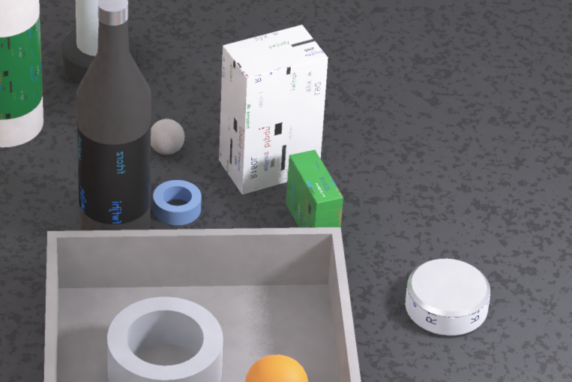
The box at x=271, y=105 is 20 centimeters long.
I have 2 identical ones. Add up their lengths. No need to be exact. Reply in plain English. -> It works out to 40 centimeters.
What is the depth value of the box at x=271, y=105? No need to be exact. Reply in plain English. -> The camera is separated from the box at x=271, y=105 by 261 centimeters.
